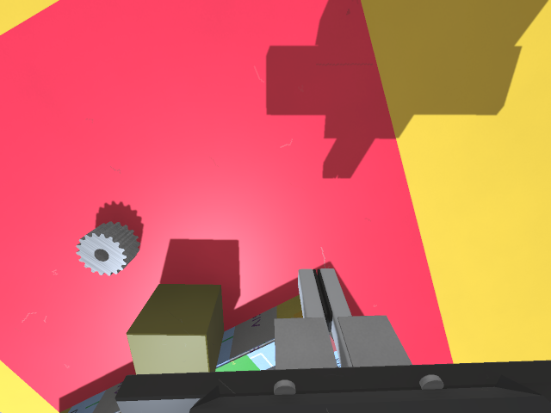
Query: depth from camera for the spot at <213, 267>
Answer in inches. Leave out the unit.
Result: 6.4
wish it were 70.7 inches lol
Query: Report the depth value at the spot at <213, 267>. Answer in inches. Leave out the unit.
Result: 6.4
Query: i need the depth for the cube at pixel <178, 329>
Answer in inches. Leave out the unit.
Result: 5.2
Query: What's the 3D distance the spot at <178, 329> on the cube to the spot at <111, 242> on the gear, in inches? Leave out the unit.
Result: 2.4
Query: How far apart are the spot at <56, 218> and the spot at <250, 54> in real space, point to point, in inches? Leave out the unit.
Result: 5.7
